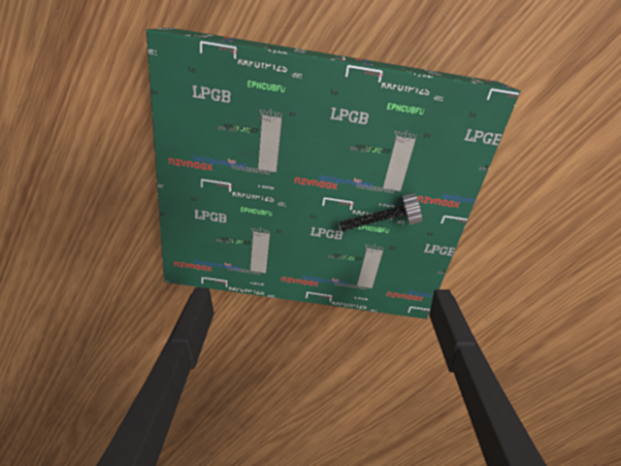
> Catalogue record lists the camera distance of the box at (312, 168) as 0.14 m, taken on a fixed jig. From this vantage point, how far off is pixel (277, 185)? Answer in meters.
0.144 m
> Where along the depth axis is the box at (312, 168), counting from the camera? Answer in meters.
0.14 m
